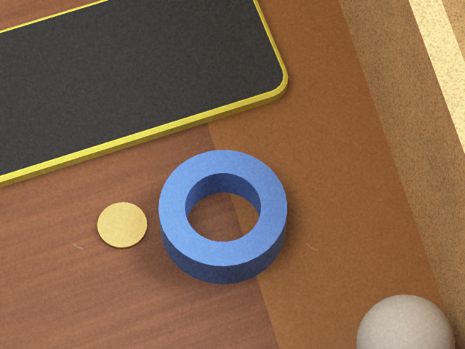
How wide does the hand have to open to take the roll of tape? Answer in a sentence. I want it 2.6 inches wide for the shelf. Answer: The roll of tape has a width of 2.1 inches.
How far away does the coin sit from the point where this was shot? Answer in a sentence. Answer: The range from the camera to the coin is 33.2 inches.
